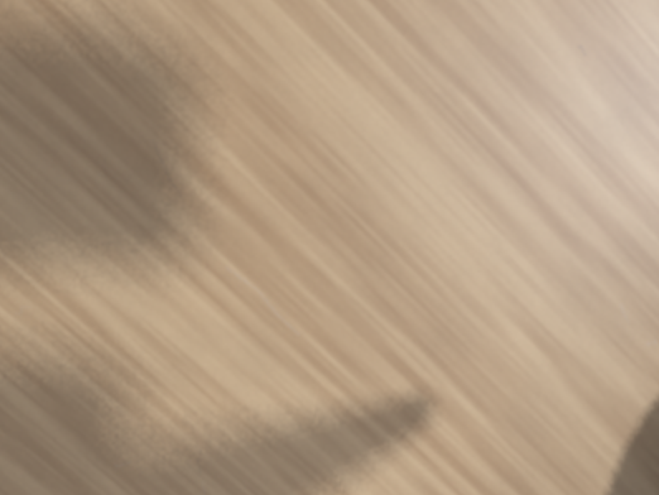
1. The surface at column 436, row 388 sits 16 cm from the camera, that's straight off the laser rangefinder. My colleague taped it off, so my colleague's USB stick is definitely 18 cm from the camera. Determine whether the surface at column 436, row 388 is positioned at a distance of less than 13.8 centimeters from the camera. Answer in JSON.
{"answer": false}
